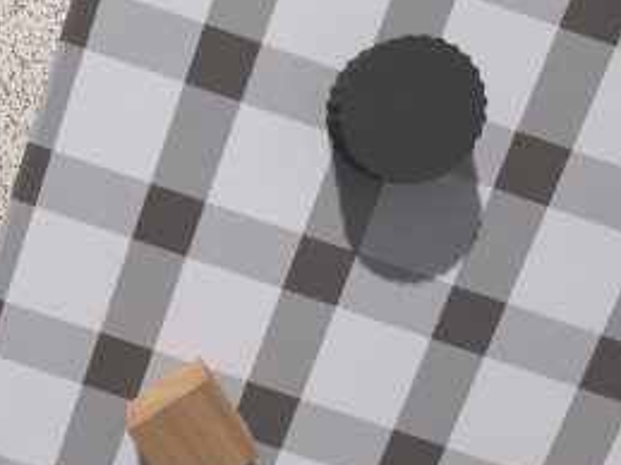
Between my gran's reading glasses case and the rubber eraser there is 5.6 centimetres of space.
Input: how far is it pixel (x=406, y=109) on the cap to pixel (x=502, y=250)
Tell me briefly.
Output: Estimated: 4.9 centimetres.
